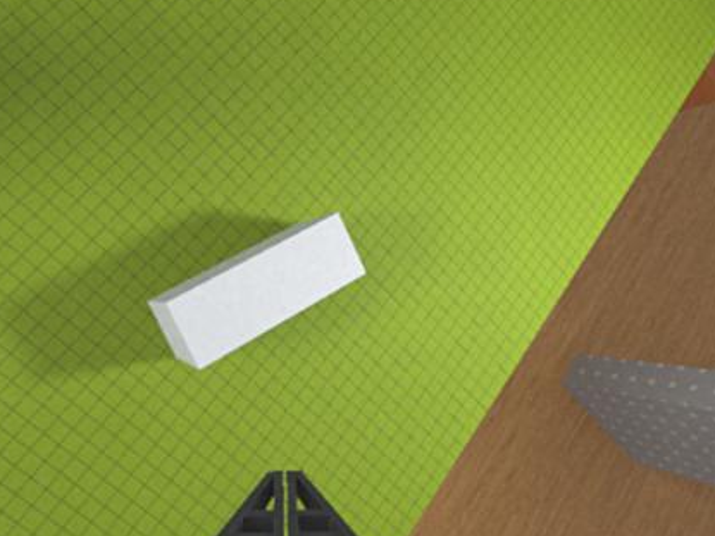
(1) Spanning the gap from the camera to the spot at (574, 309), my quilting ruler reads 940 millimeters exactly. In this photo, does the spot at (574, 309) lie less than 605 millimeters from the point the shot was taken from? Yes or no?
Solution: No.
